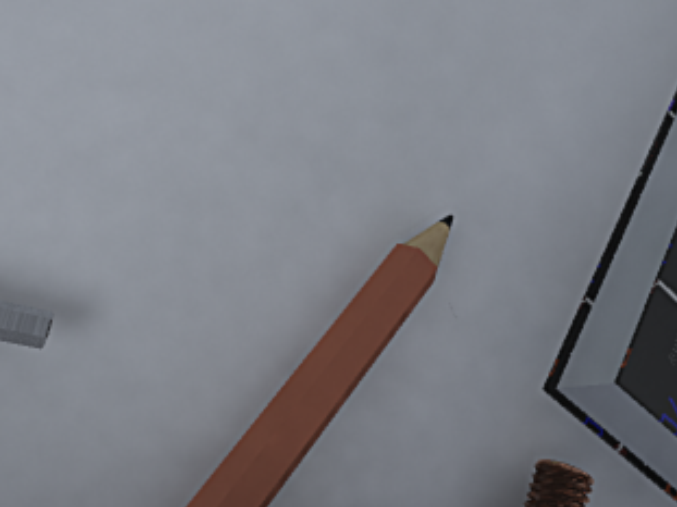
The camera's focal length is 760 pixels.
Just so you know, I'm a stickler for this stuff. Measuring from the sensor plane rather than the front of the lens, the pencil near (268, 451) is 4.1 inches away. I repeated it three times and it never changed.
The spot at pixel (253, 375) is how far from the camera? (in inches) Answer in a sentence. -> That's 4.5 inches.
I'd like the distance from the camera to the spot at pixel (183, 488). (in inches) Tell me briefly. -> 4.2 inches from the camera.
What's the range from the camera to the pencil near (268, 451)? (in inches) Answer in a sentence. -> It's 4.1 inches.
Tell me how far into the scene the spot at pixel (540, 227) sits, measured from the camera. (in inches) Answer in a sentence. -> The depth is 5.7 inches.
